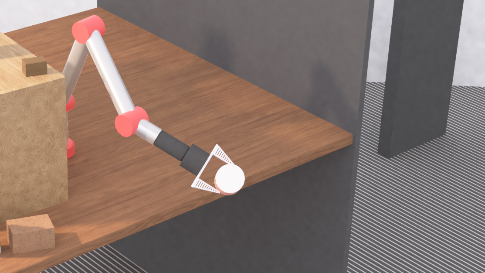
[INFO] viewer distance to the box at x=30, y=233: 9.3 ft
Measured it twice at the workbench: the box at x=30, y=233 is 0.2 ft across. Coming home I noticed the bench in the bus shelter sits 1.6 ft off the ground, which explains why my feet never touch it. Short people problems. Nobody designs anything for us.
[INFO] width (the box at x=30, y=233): 0.2 ft
